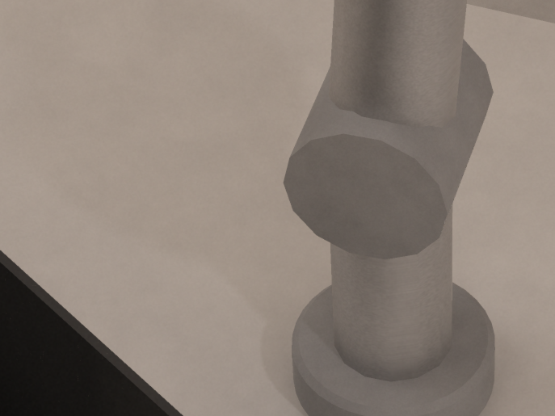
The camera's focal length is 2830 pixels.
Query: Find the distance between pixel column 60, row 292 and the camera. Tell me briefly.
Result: 5.5 feet.
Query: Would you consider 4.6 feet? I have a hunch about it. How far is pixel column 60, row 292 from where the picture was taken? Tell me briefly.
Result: Looks like 5.5 feet.
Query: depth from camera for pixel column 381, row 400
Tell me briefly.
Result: The depth is 5.1 feet.
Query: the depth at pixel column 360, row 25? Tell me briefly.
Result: 4.6 feet, roughly.
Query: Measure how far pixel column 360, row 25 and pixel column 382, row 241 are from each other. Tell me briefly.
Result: approx 0.4 feet
